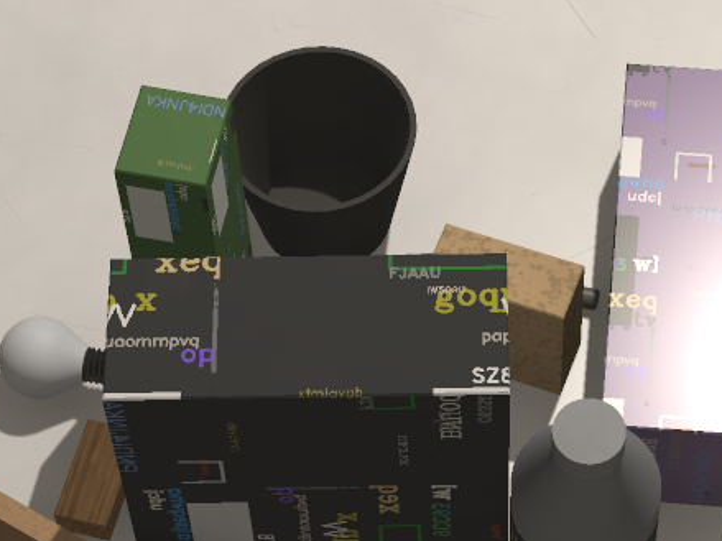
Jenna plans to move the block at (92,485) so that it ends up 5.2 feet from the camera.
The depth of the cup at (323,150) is 4.8 feet.
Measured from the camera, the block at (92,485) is 4.5 feet away.
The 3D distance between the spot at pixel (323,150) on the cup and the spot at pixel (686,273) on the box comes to 0.7 feet.
